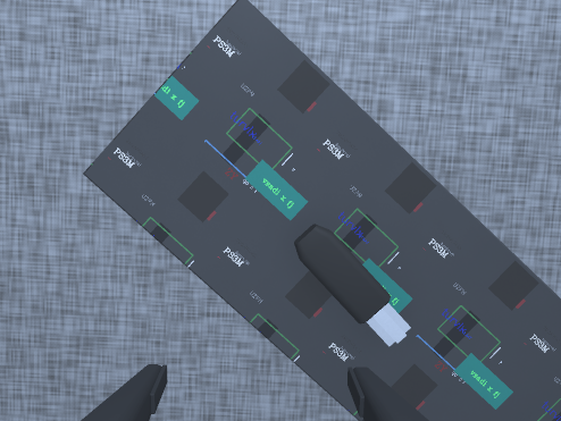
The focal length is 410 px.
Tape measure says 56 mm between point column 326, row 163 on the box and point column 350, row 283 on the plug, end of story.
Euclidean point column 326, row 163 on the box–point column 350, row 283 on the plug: 56 mm
